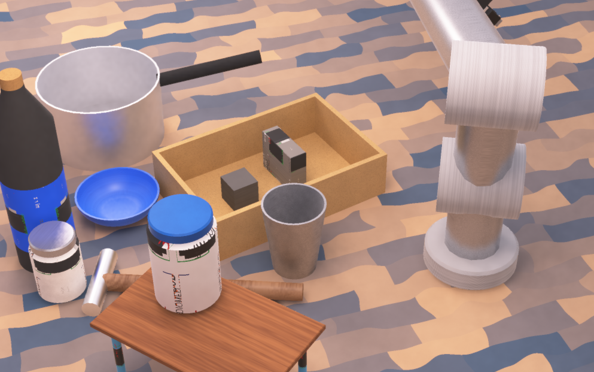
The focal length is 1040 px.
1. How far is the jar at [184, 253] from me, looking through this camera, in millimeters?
Approximately 1180 mm.
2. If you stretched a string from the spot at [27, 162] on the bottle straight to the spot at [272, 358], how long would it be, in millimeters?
Approximately 438 mm.
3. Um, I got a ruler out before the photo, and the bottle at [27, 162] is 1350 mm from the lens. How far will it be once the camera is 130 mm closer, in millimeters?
1220 mm.
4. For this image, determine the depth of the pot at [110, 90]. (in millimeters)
Approximately 1786 mm.
